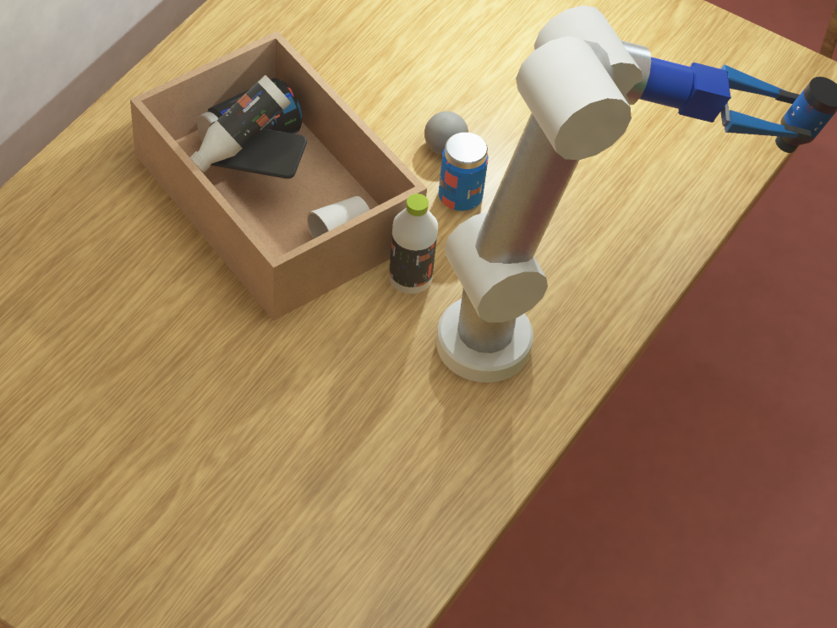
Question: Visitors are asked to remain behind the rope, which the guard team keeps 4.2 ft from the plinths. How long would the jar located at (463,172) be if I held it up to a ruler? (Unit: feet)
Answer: Approx. 0.4 ft

